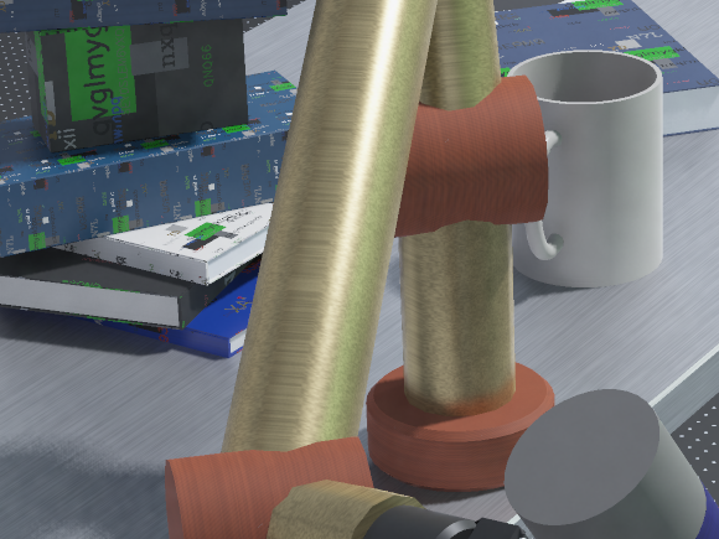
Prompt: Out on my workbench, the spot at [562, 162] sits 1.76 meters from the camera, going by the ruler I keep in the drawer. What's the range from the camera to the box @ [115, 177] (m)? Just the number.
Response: 1.75

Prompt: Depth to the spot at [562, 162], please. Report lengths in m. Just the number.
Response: 1.76

